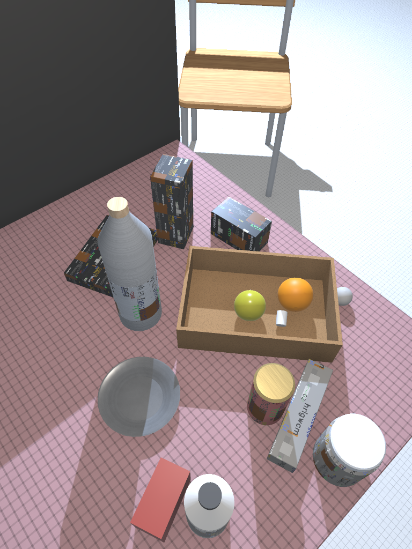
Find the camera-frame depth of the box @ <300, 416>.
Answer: 72.1 centimeters.
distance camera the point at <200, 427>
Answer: 74.4 centimeters.
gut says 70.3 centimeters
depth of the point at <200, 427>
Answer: 74.4 centimeters.
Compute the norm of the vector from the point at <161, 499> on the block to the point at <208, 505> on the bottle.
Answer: 12.3 centimeters.
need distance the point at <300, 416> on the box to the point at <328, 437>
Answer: 8.4 centimeters.
